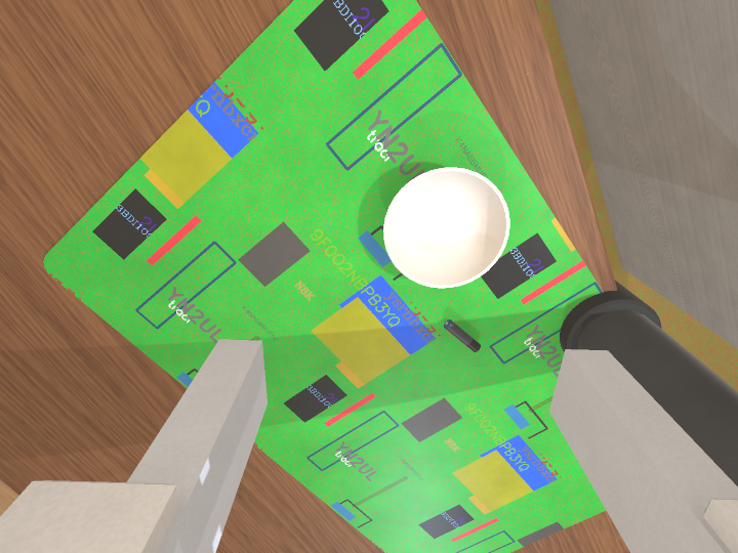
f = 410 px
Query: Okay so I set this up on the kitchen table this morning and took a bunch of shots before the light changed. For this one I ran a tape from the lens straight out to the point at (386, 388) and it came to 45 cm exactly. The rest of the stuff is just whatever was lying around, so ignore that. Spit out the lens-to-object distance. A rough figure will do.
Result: 45 cm
